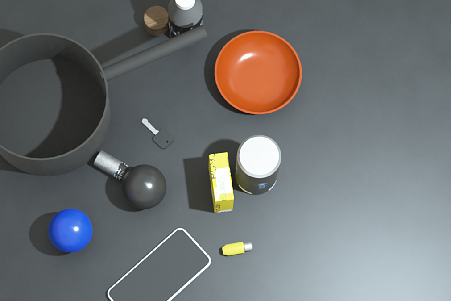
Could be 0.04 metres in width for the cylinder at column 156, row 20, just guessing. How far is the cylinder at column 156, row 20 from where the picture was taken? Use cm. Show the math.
Real span ≈ 3.8 cm
Endpoints: (144, 21), (168, 20)
Span in the image = √((168 − 144)² + (21 − 20)²) = 24 px
Focal length ≈ 1490 px
Depth = focal length × real span / span in the image = 1490 × 3.8 / 24 = 235.9 cm
